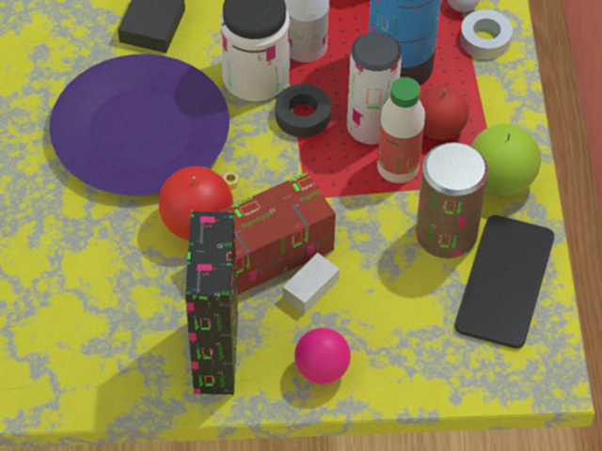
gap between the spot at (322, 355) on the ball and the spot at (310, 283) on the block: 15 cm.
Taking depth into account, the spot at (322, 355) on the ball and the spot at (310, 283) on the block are 15 cm apart.
